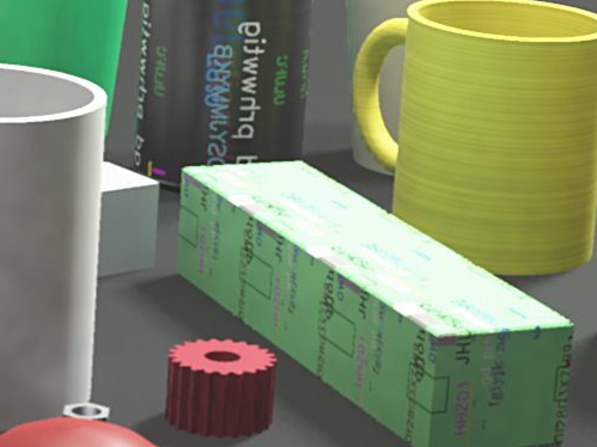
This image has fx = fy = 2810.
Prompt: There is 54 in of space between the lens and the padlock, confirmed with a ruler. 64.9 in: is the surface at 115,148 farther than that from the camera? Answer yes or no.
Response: No.

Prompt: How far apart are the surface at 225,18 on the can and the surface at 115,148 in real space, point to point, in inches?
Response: 4.3 in.

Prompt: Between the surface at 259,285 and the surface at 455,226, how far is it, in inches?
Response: 4.5 in.

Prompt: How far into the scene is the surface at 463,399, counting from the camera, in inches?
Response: 32.6 in.

